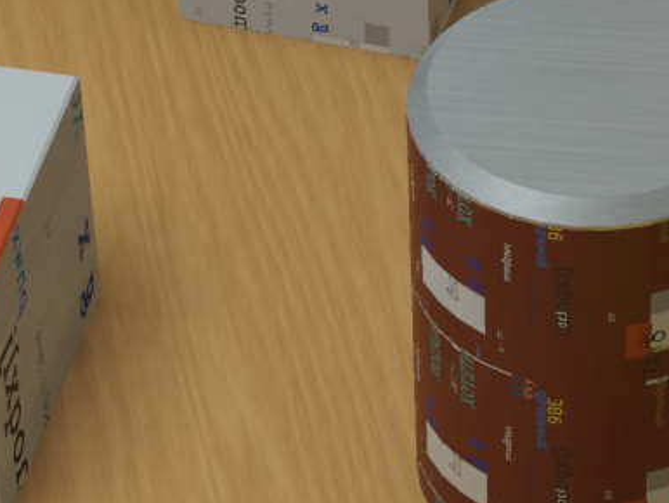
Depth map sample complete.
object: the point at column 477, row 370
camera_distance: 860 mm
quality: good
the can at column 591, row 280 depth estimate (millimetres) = 831
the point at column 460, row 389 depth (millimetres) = 868
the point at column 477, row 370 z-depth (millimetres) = 860
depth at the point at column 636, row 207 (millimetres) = 822
